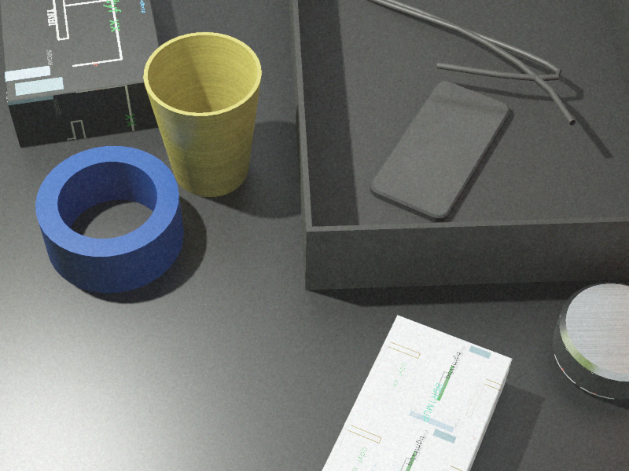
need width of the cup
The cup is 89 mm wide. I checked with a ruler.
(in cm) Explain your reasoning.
Real size ~ 8.9 cm (your figure)
No estimate is needed, so the answer is 8.9 cm.
